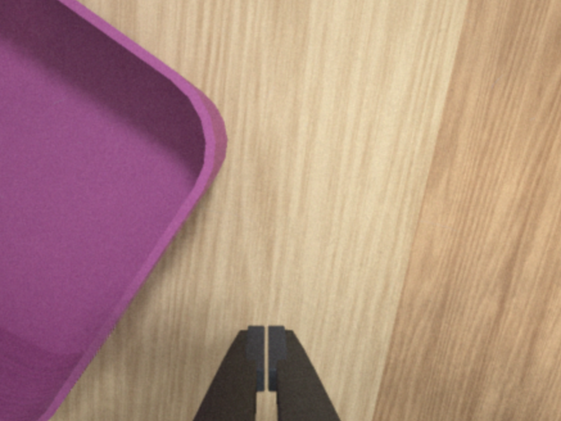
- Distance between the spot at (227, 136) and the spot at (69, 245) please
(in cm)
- ~10.1 centimetres
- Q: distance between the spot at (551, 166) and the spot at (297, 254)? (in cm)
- ~14.3 centimetres
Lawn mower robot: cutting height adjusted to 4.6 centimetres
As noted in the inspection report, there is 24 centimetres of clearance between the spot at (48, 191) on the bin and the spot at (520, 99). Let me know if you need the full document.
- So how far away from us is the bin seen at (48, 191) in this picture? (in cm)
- ~17.3 centimetres
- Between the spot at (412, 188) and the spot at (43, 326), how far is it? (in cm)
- ~21.2 centimetres
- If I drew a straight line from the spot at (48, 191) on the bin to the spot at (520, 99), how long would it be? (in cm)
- 24 centimetres
